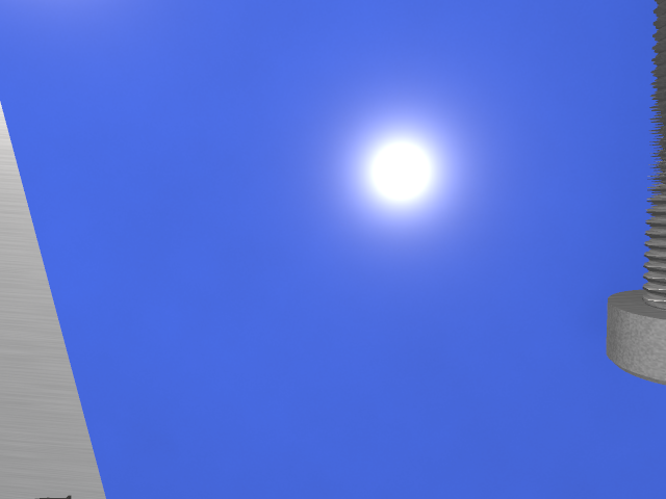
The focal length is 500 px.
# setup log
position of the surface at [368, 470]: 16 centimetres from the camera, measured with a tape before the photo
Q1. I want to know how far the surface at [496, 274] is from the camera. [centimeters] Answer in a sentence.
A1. It's 14.8 centimetres away.

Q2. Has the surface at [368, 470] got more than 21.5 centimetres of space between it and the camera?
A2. no

